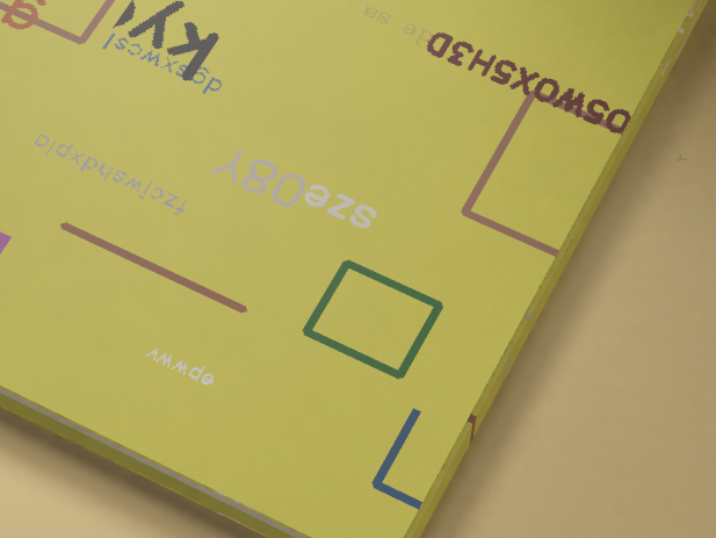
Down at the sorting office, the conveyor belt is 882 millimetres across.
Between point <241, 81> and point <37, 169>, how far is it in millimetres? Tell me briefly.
Looks like 43 millimetres.

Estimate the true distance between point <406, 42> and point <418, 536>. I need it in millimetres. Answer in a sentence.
It's about 101 millimetres.

